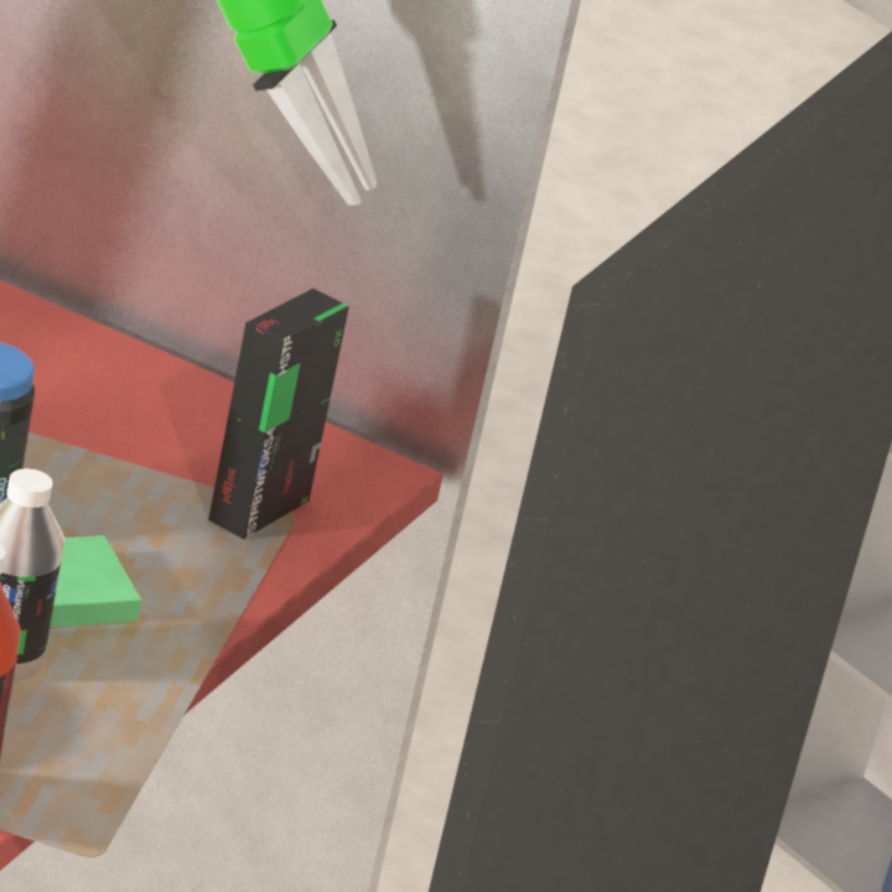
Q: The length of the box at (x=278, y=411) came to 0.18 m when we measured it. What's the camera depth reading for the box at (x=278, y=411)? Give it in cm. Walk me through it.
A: Physical span = 18.0 cm (your figure)
Edge pixels: (252, 532), (301, 293)
Span in the image = sqrt((301 - 252)**2 + (532 - 293)**2) = 244 px
Focal length ~ 3930 px
Depth = focal length * physical span / span in the image = 3930 * 18.0 / 244 = 289.9 cm
